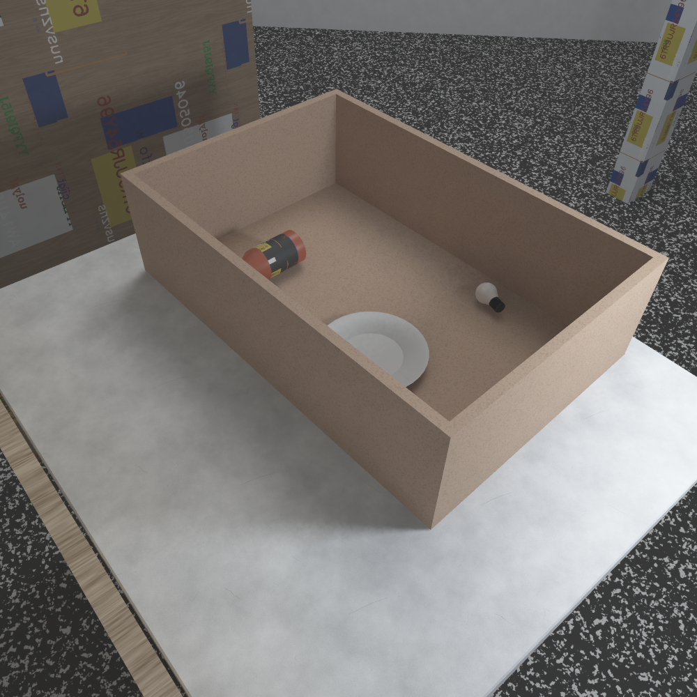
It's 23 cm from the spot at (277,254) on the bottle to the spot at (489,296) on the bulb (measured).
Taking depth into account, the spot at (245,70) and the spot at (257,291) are 60 cm apart.
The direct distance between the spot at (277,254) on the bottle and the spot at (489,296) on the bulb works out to 23 cm.
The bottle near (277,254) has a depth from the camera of 71 cm.
